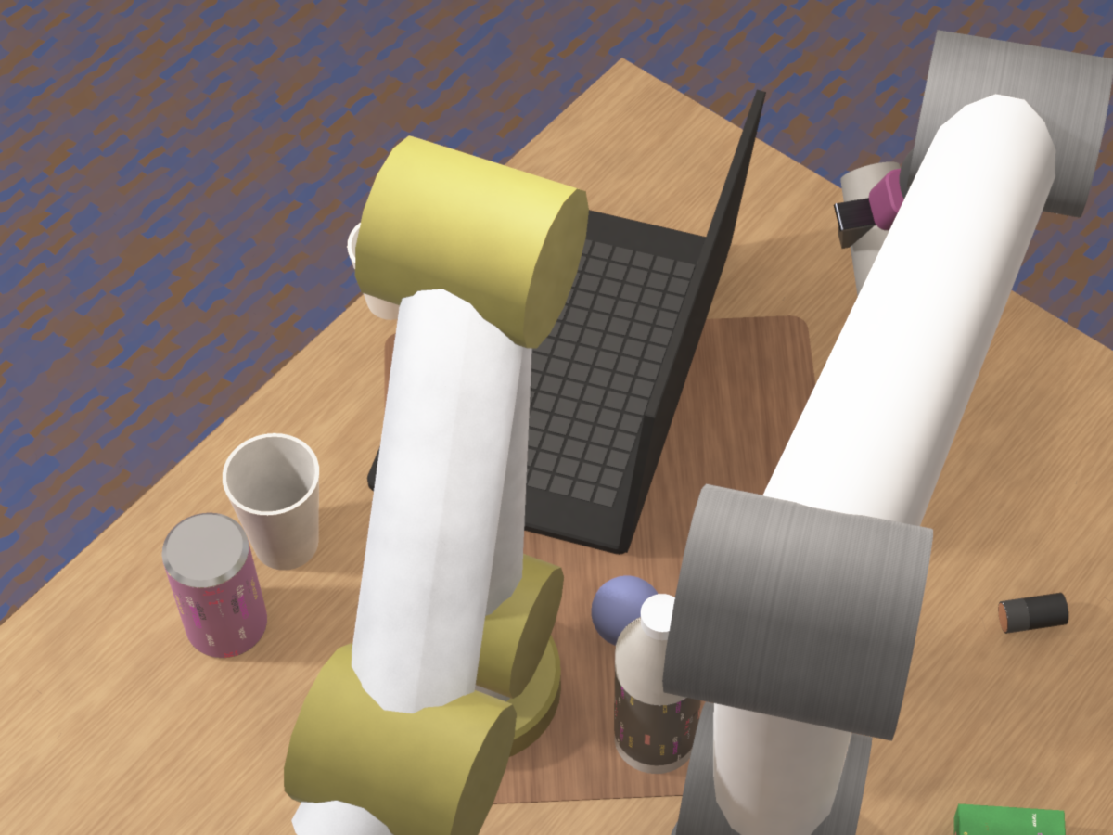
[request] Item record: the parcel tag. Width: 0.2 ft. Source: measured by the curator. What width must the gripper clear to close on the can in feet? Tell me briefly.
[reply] I'd estimate 0.2 ft.
